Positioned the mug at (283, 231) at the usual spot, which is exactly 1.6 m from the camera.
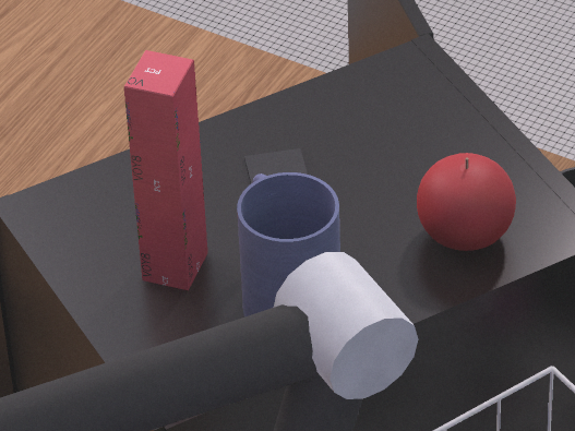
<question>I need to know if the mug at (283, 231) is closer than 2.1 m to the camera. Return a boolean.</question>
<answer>True</answer>
